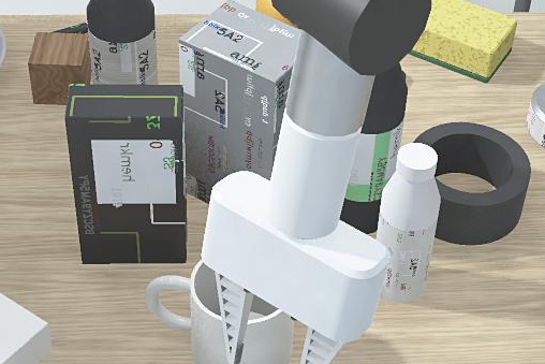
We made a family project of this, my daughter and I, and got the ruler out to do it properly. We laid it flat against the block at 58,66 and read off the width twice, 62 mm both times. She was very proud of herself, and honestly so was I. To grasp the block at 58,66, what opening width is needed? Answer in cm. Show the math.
Physical span = 6.2 cm (your figure)
So the width is 6.2 cm.
